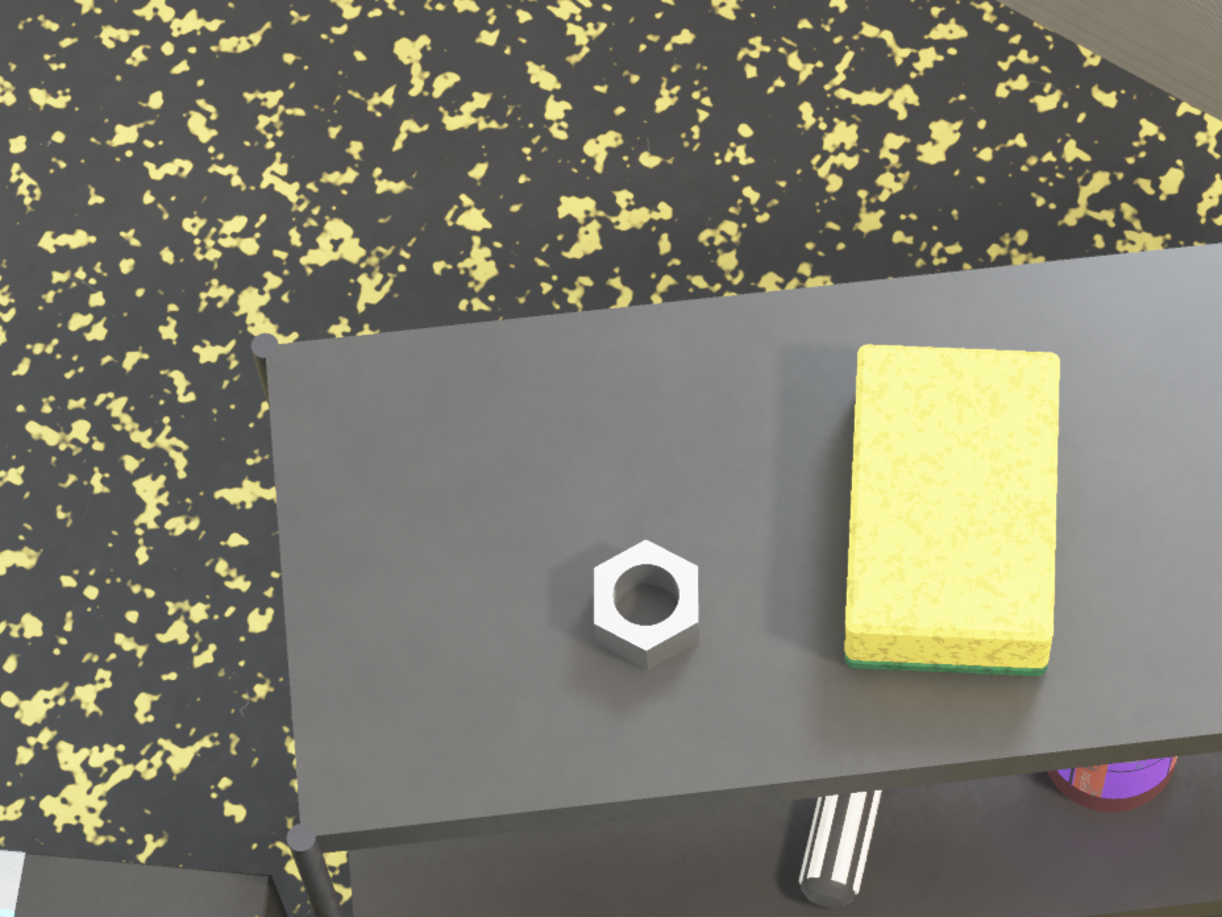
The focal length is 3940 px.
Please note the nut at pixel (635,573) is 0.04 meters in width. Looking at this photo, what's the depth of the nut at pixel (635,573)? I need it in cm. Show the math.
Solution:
True span ≈ 4.0 cm (from the question)
Edges: (594, 604), (698, 604)
Apparent span = 698 - 594 = 104 px
Depth = focal length · true span / apparent span = 3940 · 4.0 / 104 = 151.5 cm
